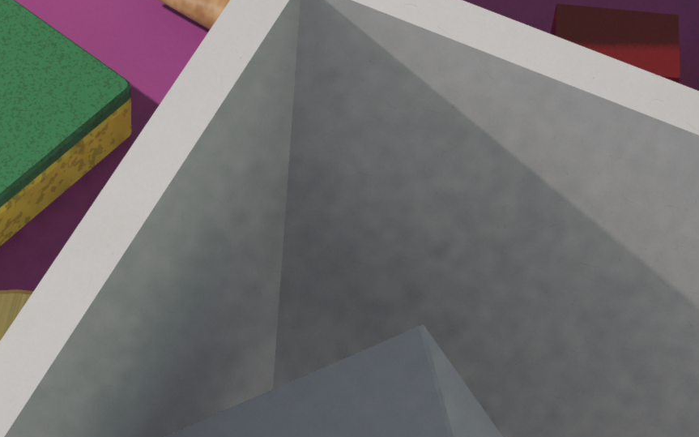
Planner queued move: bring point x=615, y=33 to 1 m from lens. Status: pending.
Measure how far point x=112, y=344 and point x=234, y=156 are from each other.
0.054 m
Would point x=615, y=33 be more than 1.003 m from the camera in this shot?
Nope
